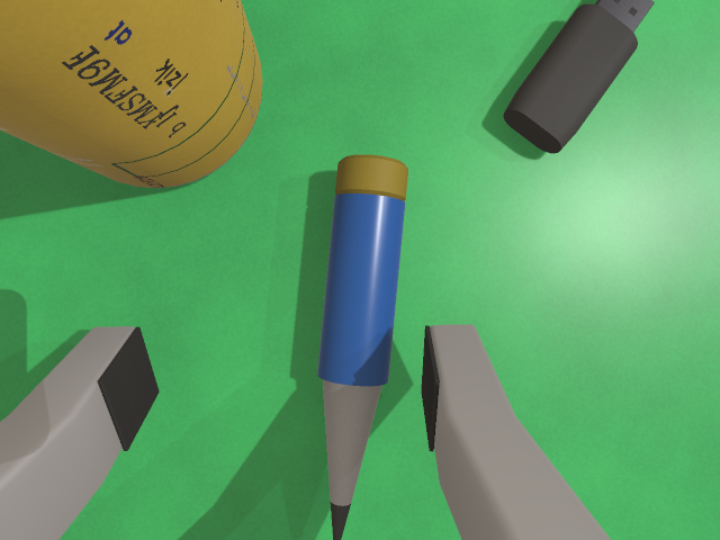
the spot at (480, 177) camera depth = 12.7 cm
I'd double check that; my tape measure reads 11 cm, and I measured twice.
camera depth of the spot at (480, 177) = 11 cm
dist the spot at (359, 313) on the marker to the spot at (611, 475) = 7.3 cm
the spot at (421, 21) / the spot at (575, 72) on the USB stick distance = 3.6 cm
